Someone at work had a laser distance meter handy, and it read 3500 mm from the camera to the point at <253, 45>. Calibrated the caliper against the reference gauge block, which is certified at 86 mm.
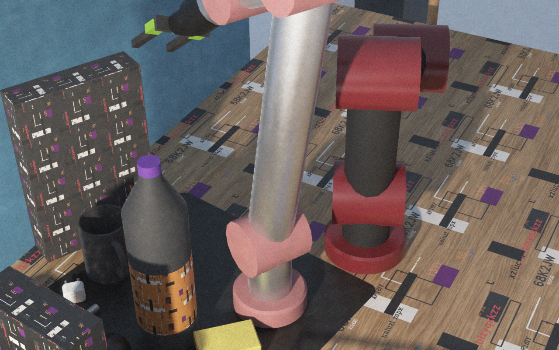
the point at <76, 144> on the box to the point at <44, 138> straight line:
57 mm
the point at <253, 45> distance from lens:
3500 mm
